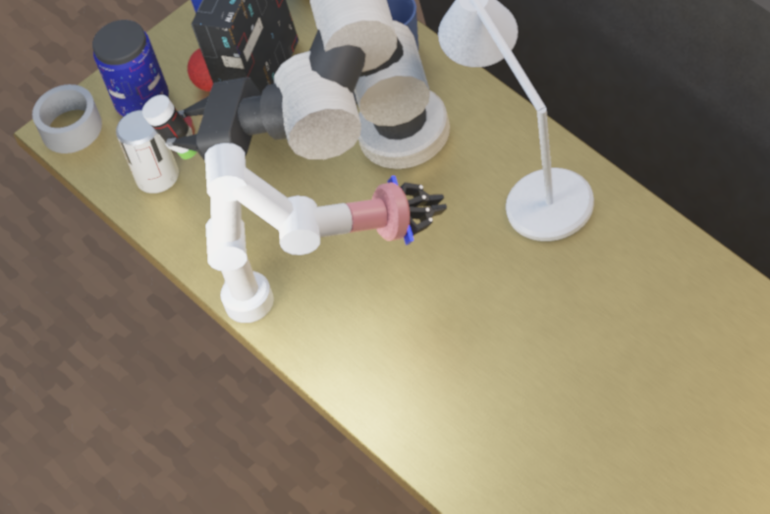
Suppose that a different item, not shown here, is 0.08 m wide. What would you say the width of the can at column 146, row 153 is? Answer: ~0.06 m
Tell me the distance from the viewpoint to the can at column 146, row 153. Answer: ~4.2 m
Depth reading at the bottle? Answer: ~4.1 m
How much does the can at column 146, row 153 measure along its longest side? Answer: ~0.13 m
